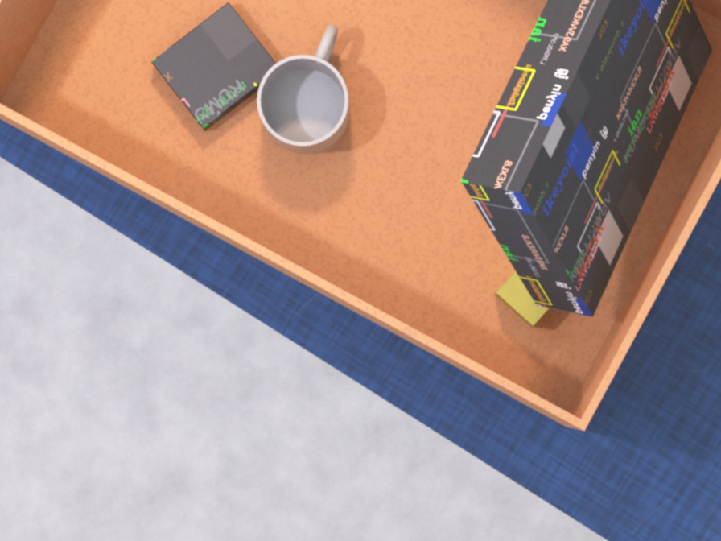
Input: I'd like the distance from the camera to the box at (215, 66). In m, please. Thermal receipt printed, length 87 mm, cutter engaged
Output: 2.33 metres.
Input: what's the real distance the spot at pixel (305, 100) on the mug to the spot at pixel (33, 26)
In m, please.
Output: 0.25 metres.
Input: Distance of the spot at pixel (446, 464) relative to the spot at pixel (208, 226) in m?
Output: 1.12 metres.
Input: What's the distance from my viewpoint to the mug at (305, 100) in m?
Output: 2.35 metres.
